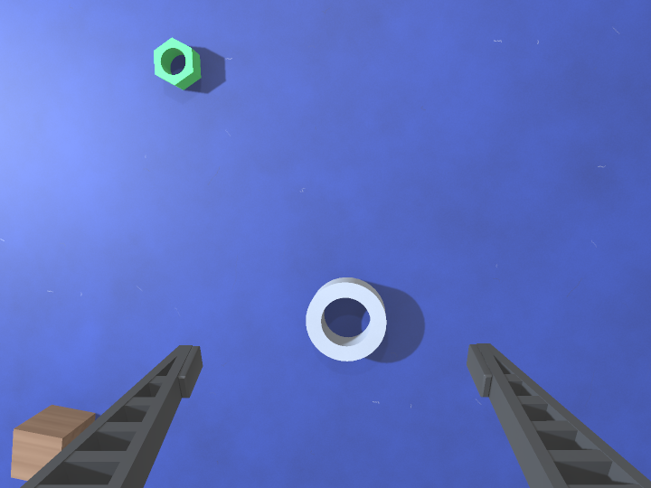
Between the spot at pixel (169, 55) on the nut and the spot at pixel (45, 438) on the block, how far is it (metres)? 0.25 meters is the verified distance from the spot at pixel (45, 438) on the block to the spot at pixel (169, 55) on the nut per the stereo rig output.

0.25 meters.

